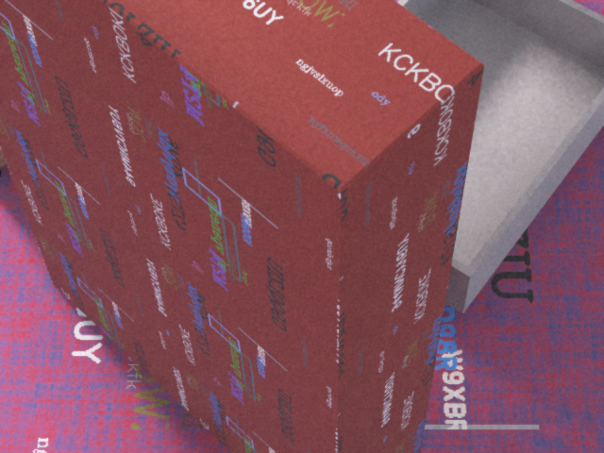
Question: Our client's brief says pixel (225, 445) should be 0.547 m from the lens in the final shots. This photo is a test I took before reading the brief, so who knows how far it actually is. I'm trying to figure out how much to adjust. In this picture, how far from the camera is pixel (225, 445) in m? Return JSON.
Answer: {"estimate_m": 0.608}

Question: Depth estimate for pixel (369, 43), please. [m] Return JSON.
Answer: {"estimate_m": 0.348}

